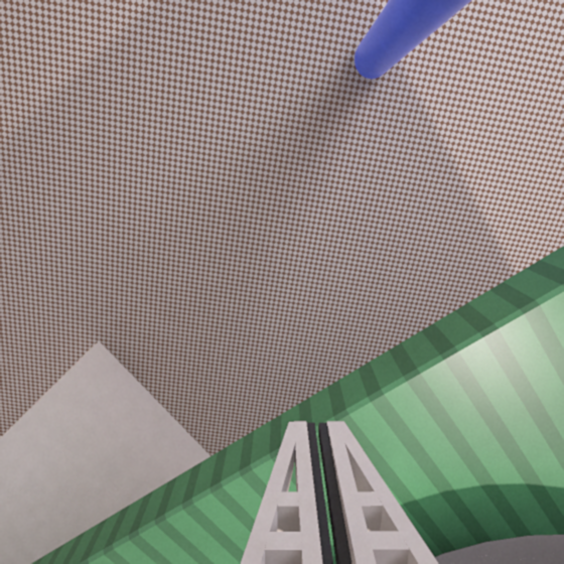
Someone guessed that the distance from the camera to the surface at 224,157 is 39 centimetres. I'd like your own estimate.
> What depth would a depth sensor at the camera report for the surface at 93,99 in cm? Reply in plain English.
I'd say 92.8 centimeters.
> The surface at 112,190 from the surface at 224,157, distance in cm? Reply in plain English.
31.7 centimeters or so.
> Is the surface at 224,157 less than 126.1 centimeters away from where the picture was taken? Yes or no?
Yes.
